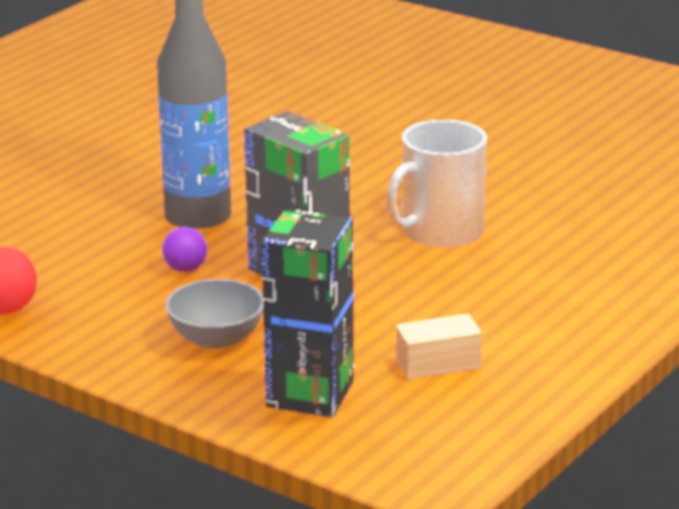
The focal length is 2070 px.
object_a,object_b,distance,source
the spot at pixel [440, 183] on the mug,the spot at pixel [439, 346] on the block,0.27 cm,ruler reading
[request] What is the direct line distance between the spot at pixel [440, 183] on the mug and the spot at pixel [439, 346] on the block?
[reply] Roughly 0.27 metres. The 0.27 cm figure must have the wrong number or unit.
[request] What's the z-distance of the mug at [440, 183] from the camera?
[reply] Roughly 2.22 metres.
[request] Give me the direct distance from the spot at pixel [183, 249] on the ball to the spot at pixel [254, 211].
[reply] That's roughly 0.09 metres.
